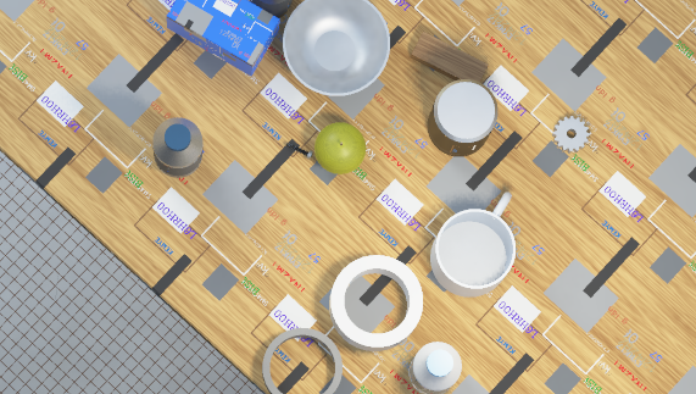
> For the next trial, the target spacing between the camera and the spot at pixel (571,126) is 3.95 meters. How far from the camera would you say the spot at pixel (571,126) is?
3.76 meters
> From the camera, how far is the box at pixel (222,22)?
3.7 meters
